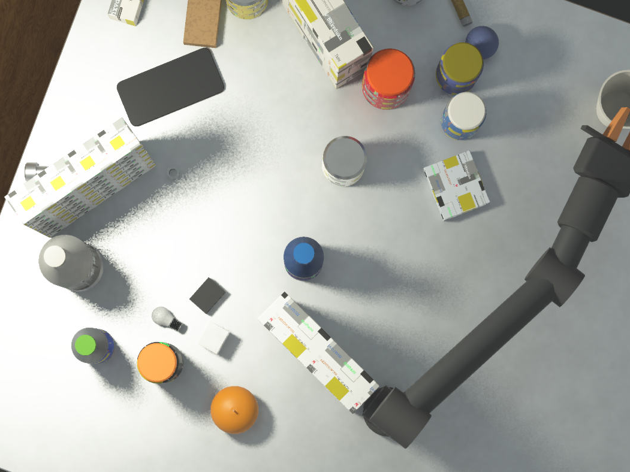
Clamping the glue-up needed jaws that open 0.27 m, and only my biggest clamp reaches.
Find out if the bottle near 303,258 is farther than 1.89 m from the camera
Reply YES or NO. YES.
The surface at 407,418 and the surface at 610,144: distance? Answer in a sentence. The straight-line distance between the surface at 407,418 and the surface at 610,144 is 0.49 m.
